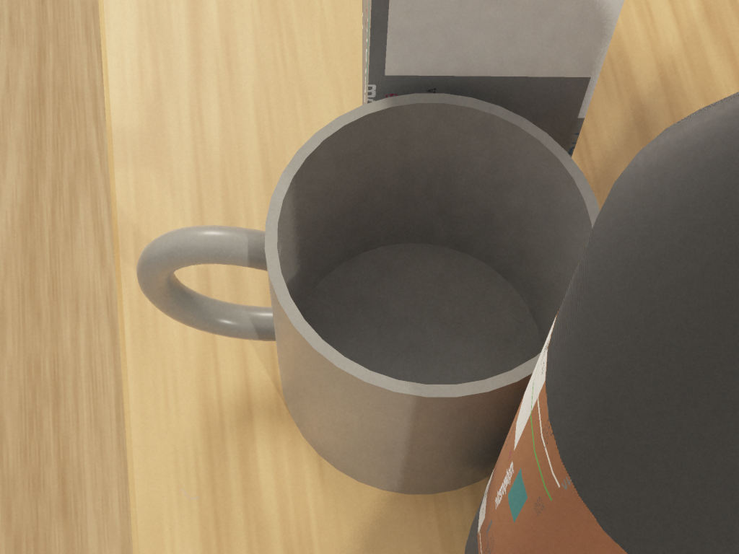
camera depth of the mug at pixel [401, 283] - 374 mm
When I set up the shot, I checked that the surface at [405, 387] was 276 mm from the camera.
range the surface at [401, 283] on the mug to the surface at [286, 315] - 96 mm
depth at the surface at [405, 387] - 276 mm
